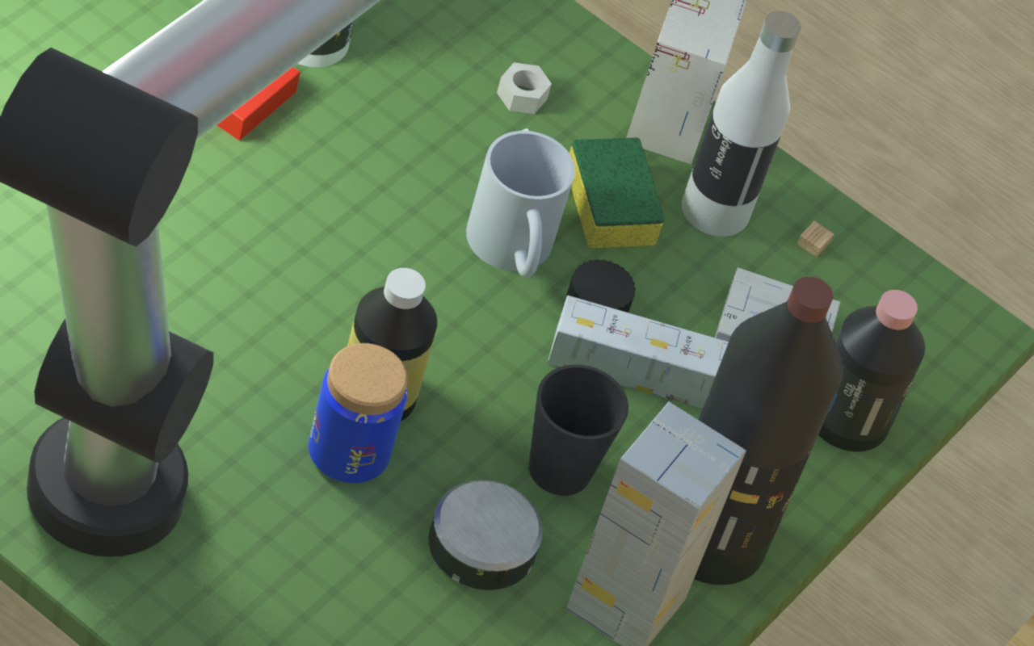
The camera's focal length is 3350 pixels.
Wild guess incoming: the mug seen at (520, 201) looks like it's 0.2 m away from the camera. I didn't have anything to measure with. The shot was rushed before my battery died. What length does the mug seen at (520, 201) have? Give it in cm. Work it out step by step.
Distance: about 276.4 cm
Edges: (498, 267), (540, 133)
Size in the image = sqrt((540 - 498)^2 + (267 - 133)^2) = 140 px
Actual size = distance * size in the image / focal length = 276.4 * 140 / 3350 = 11.6 cm
